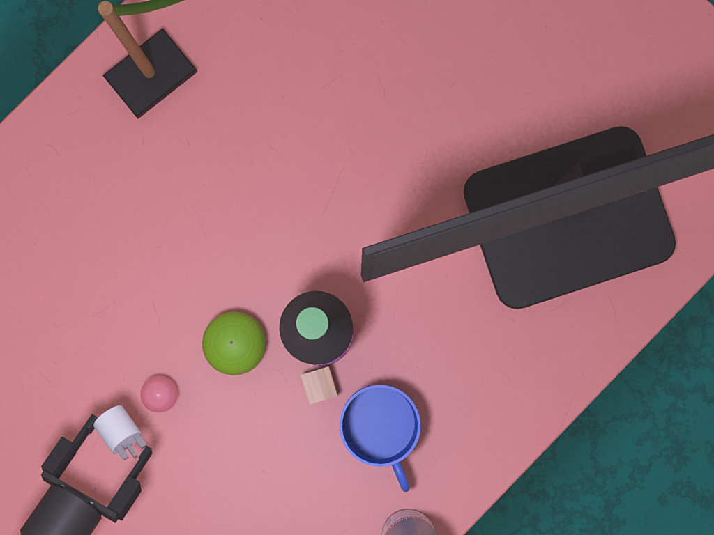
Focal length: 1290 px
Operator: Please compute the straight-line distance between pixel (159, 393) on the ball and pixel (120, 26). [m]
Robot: 0.42 m
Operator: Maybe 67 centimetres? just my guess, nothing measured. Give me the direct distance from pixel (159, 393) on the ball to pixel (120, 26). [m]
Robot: 0.42 m
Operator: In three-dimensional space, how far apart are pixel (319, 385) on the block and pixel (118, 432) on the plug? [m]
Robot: 0.24 m
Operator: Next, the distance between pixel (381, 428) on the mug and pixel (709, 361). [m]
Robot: 1.1 m
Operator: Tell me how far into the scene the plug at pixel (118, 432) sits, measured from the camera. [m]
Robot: 1.34 m
